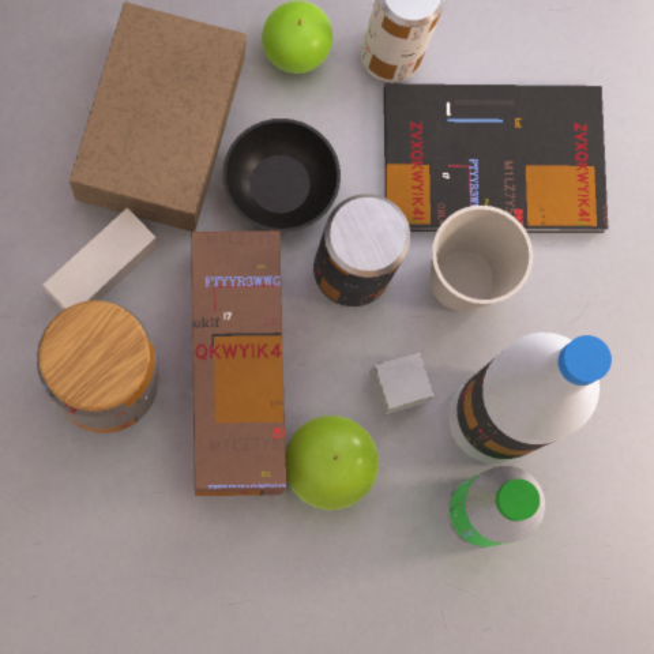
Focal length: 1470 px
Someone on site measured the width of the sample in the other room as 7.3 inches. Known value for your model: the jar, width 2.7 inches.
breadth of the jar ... 2.7 inches
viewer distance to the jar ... 33 inches
